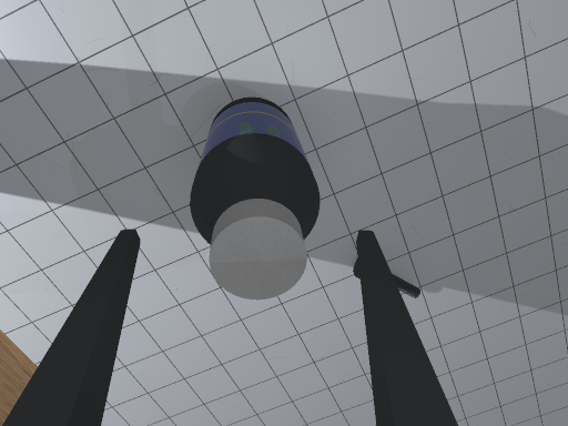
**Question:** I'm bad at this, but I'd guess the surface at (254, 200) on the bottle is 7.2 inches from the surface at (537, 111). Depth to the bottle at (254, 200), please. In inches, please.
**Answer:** Roughly 5.1 inches

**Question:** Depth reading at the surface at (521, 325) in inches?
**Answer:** Roughly 12.9 inches

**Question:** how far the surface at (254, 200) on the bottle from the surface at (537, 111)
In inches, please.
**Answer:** Roughly 8.3 inches

